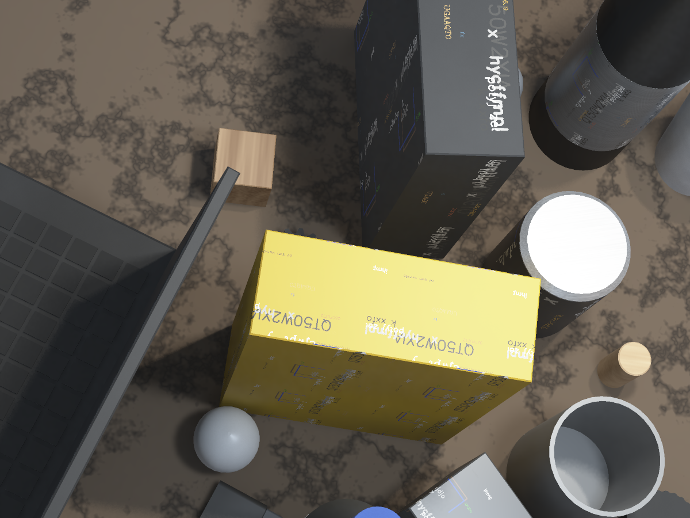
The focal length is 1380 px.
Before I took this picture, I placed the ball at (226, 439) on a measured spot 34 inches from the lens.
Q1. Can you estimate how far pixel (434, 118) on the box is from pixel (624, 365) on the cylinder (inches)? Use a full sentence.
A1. In the real scene, pixel (624, 365) on the cylinder and pixel (434, 118) on the box are separated by 9.8 inches, point to point.

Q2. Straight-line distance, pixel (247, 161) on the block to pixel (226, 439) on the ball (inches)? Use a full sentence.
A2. The Euclidean distance from pixel (247, 161) on the block to pixel (226, 439) on the ball measures 7.4 inches.

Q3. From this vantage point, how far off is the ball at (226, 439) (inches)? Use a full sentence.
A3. Relative to the camera, the ball at (226, 439) sits at a depth of 34 inches.

